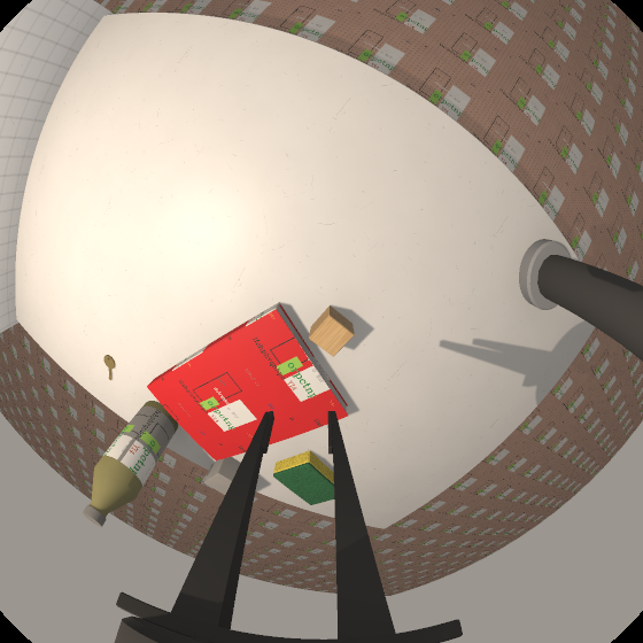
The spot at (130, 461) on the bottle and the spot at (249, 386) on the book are 19.8 centimeters apart.
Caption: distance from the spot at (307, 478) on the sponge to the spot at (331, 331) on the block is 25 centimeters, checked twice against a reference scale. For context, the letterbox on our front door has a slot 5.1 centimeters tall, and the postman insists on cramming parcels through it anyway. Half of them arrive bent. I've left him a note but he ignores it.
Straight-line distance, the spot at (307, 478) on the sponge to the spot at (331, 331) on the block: 25 centimeters.
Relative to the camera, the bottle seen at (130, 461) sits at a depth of 25.4 centimeters.
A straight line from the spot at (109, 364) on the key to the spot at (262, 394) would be 27.1 centimeters long.
